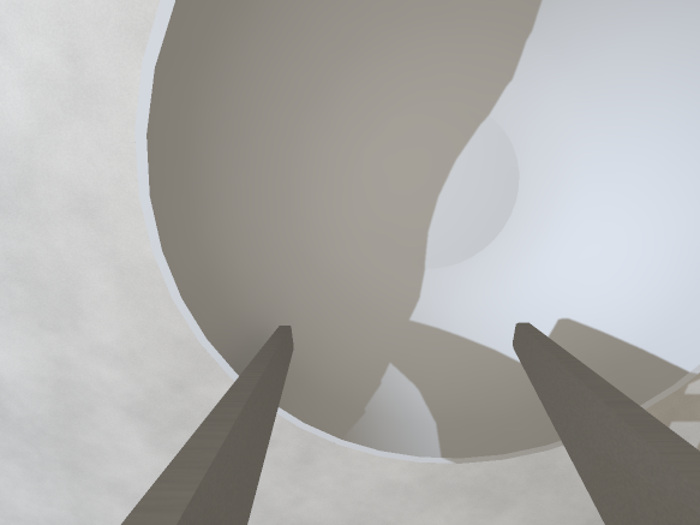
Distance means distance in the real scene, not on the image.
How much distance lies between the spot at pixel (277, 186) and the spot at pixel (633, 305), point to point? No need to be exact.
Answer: approx. 15 centimeters
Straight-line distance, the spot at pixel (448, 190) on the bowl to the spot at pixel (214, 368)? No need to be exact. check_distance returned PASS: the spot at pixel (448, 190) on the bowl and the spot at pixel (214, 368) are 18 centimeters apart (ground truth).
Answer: 18 centimeters
